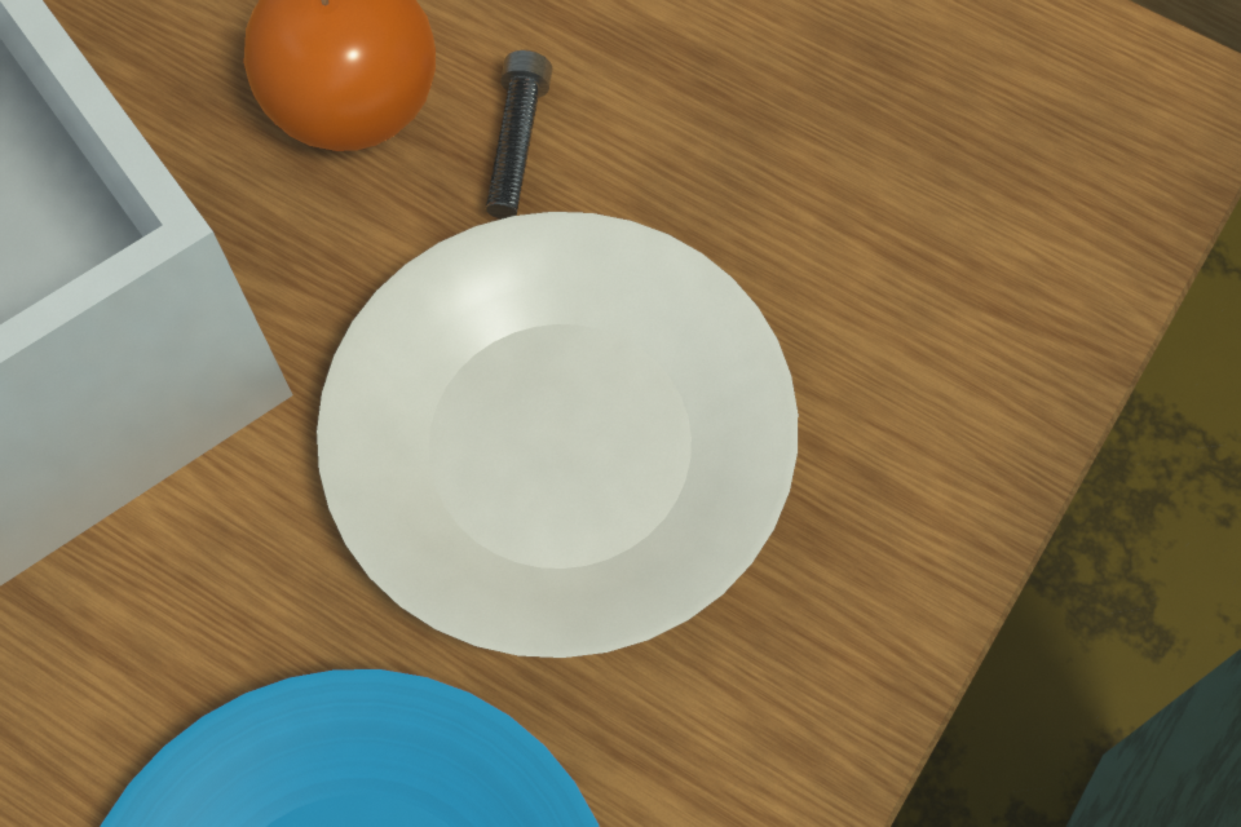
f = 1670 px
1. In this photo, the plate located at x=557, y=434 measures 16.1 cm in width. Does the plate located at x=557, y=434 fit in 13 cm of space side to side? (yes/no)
No
